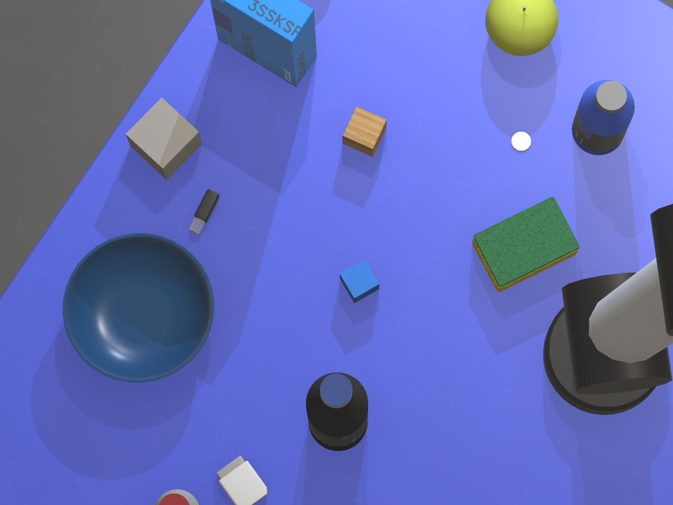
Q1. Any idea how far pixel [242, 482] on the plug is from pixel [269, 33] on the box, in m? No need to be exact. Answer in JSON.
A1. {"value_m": 0.5}

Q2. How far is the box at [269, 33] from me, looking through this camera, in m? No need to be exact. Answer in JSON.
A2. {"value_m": 2.4}

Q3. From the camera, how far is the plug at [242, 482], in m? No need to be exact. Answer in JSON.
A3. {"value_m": 2.5}

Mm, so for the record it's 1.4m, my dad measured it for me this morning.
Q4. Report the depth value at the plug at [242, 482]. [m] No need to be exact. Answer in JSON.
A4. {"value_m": 1.4}

